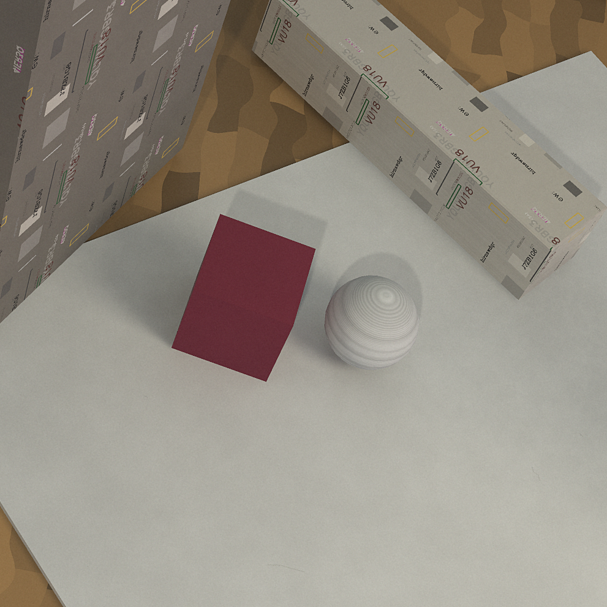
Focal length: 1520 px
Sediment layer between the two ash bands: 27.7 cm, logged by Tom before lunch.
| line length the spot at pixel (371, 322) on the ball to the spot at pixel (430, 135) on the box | 12 cm |
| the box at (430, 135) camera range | 74 cm |
